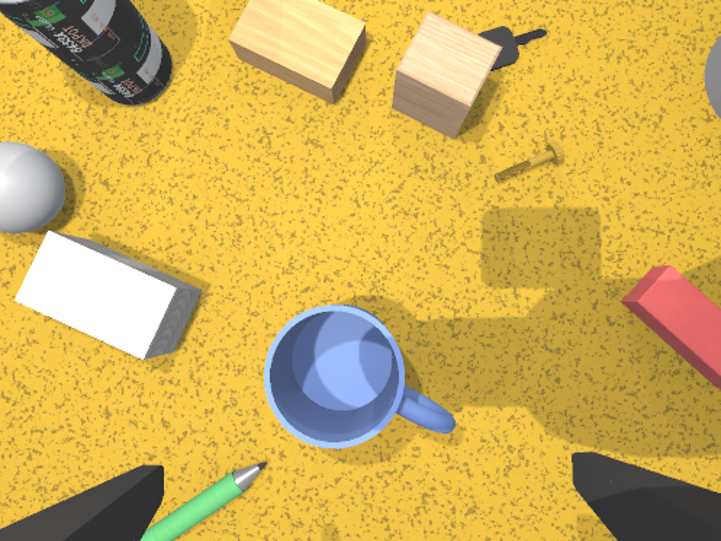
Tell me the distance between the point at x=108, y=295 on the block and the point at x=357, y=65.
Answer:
about 21.7cm
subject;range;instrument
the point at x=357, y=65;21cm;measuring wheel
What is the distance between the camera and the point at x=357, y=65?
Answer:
21cm
